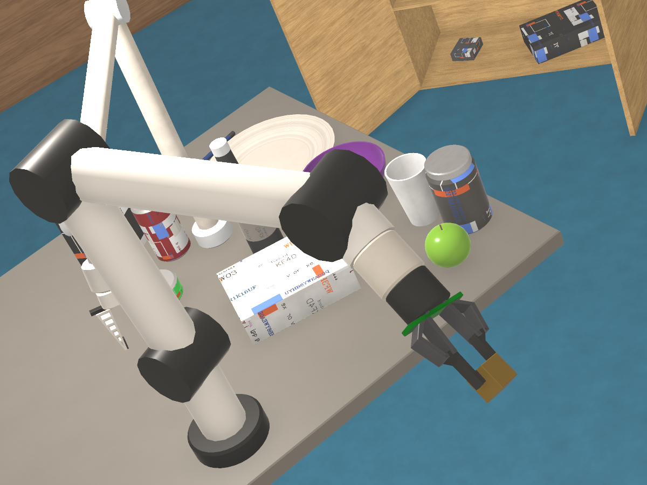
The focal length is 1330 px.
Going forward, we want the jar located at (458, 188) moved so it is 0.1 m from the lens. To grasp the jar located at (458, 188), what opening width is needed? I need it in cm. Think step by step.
Distance from the camera ≈ 210.7 cm
Opposite edges: (434, 198), (481, 180)
Span in pixels = √((481 - 434)² + (198 - 180)²) = 50 px
Real span = distance from the camera · span in pixels / focal length = 210.7 · 50 / 1330 = 7.9 cm
